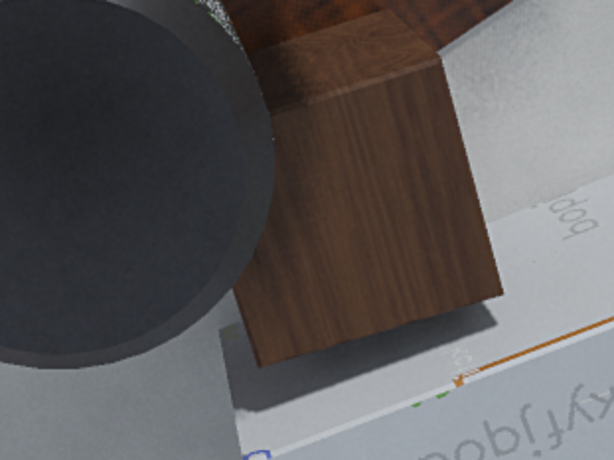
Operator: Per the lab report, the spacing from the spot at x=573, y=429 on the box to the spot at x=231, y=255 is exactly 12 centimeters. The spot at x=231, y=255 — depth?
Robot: 16.2 centimeters
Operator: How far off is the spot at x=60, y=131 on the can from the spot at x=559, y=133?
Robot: 17.6 centimeters
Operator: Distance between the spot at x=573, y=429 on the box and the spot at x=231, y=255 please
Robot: 12 centimeters
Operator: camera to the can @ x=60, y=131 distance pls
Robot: 15.3 centimeters
